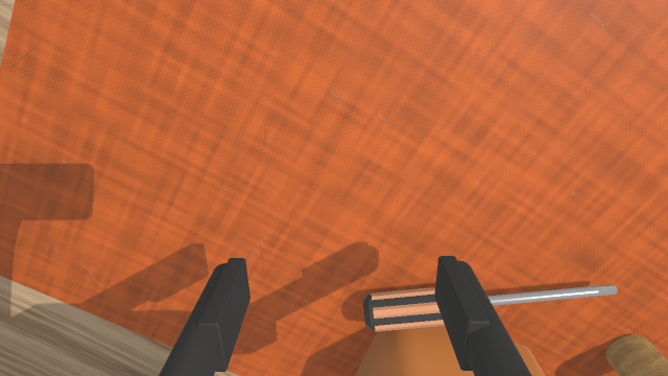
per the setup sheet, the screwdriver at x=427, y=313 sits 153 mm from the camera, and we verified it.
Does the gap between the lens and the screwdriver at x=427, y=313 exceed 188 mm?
no
